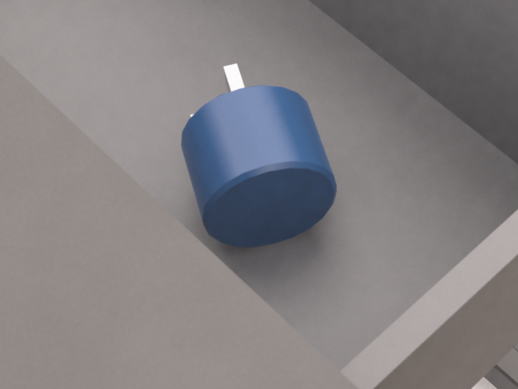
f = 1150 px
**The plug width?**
Approximately 3.8cm.

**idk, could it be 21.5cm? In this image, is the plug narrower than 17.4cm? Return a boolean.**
True

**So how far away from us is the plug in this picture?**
Maybe 31.2cm.

